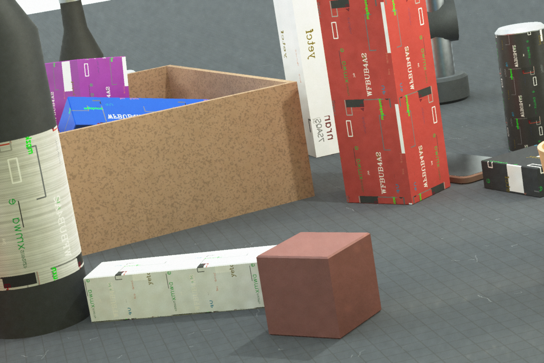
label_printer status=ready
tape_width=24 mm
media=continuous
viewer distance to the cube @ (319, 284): 912 mm
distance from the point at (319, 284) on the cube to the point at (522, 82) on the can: 538 mm
